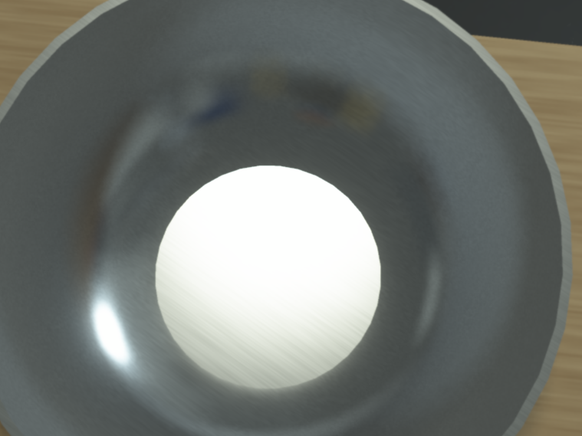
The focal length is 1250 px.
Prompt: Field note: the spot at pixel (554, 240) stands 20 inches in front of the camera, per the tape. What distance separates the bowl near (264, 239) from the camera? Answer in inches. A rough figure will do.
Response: 23 inches.

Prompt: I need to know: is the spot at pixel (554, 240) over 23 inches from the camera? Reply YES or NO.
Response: NO.

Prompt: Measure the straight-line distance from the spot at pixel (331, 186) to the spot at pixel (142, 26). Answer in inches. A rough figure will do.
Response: 5 inches.

